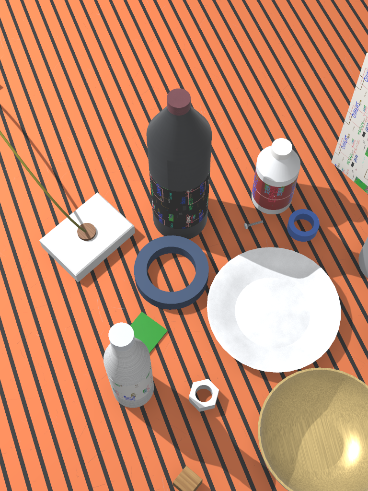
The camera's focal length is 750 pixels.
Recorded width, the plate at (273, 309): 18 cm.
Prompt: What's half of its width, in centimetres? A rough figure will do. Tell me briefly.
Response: That comes to 9 cm.

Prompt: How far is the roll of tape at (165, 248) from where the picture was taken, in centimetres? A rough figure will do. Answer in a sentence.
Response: Seen from the camera, the roll of tape at (165, 248) lies at a depth of 106 cm.

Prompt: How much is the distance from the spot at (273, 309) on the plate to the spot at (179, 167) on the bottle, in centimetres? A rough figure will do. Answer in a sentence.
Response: From the spot at (273, 309) on the plate to the spot at (179, 167) on the bottle it is 26 cm.

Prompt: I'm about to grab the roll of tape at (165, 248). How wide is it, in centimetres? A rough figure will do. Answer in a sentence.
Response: Measured across, the roll of tape at (165, 248) comes to 10 cm.

